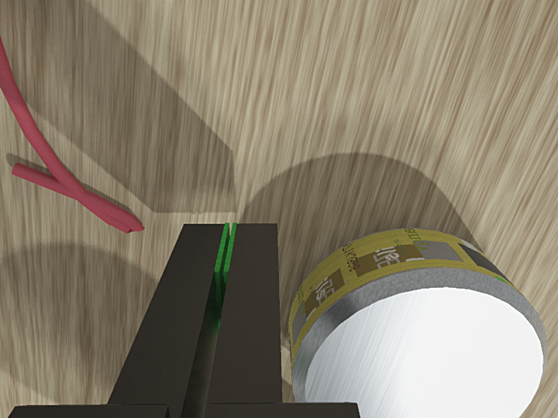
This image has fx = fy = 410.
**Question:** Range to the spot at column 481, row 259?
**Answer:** 133 millimetres.

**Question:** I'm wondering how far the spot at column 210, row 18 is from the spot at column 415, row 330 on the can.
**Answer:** 111 millimetres.

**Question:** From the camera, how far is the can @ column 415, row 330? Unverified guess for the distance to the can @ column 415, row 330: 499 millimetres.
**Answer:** 123 millimetres.

